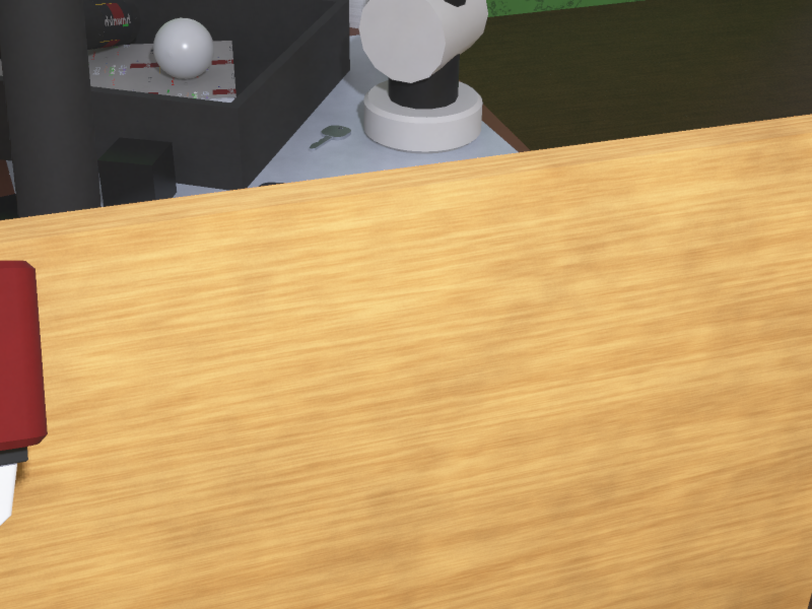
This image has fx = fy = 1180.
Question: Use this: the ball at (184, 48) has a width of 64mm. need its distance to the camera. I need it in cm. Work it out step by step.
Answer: Real span = 6.4 cm (as stated)
Endpoints: (153, 48), (213, 48)
Apparent span = 213 - 153 = 60 px
Distance = focal length · real span / apparent span = 1180 · 6.4 / 60 = 125.9 cm
